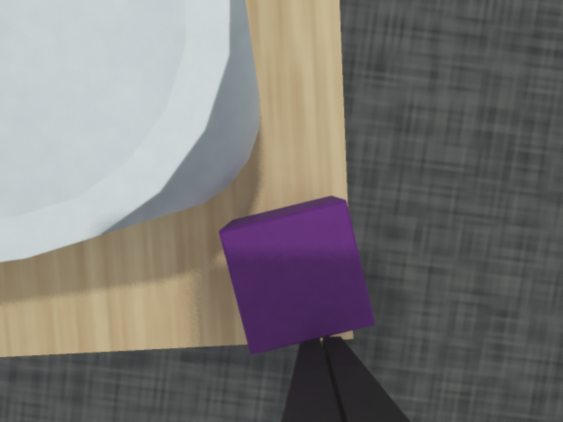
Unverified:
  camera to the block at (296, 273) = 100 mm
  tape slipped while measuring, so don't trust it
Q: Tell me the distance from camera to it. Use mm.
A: 119 mm
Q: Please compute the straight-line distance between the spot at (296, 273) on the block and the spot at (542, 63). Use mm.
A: 112 mm
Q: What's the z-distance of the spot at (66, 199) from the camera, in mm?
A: 149 mm
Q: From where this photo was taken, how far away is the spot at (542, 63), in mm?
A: 151 mm
